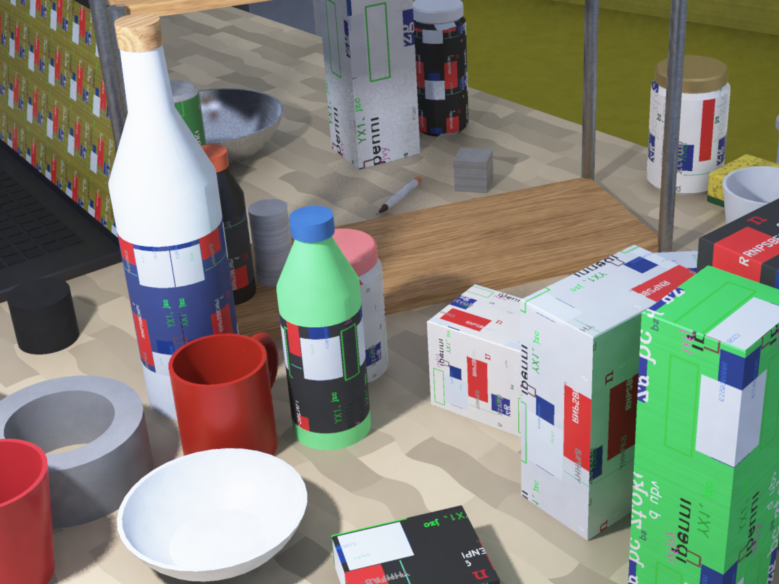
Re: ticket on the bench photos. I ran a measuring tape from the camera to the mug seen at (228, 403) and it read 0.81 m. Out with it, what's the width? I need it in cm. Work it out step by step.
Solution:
Distance from the camera = 81.0 cm (your figure)
Opposite edges: (173, 394), (271, 394)
Size in pixels = 271 - 173 = 98 px
Focal length ≈ 1250 px
True size = distance from the camera · size in pixels / focal length = 81.0 · 98 / 1250 = 6.4 cm
